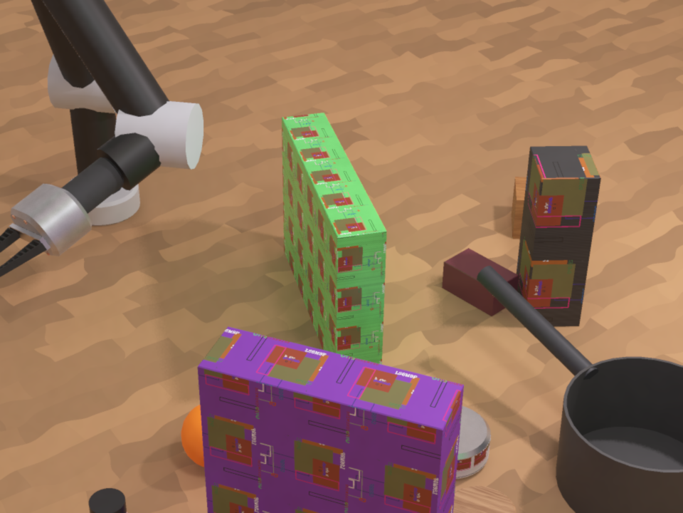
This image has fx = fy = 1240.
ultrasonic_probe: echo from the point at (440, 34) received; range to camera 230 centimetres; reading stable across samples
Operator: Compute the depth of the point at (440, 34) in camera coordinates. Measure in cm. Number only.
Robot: 230
